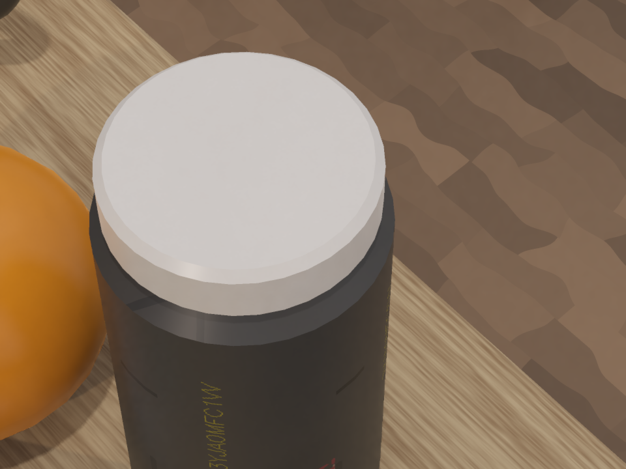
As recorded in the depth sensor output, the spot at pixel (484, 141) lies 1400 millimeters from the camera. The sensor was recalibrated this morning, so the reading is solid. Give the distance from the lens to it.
The distance from the camera to the spot at pixel (484, 141) is 1400 millimeters.
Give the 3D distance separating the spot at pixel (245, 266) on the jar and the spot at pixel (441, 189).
The direct distance between the spot at pixel (245, 266) on the jar and the spot at pixel (441, 189) works out to 1100 millimeters.
